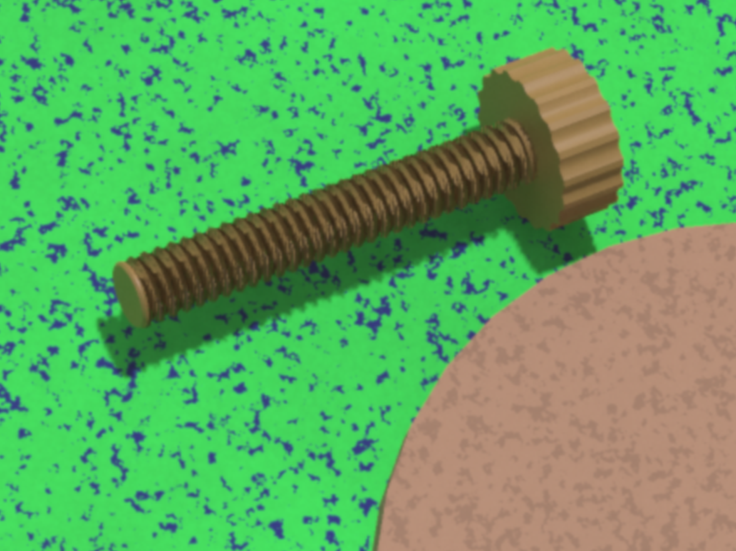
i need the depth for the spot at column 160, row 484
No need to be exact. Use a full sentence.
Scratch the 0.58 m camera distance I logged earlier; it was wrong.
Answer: The depth of the spot at column 160, row 484 is 0.51 m.
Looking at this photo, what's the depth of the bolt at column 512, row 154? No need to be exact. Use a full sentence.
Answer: The bolt at column 512, row 154 is at a depth of 0.52 m.
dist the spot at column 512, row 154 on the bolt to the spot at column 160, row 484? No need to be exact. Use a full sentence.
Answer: The straight-line distance between the spot at column 512, row 154 on the bolt and the spot at column 160, row 484 is 0.05 m.
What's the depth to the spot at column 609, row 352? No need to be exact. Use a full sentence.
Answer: Measured from the camera, the spot at column 609, row 352 is 0.52 m away.
